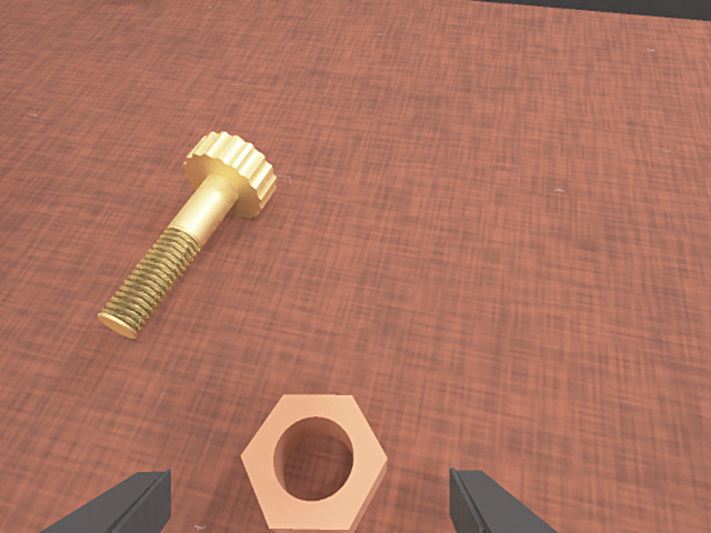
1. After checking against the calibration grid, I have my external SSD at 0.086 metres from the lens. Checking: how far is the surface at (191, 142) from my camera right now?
~0.258 metres.
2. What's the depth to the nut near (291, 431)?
~0.156 metres.
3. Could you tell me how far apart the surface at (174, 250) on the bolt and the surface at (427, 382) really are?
~0.108 metres.
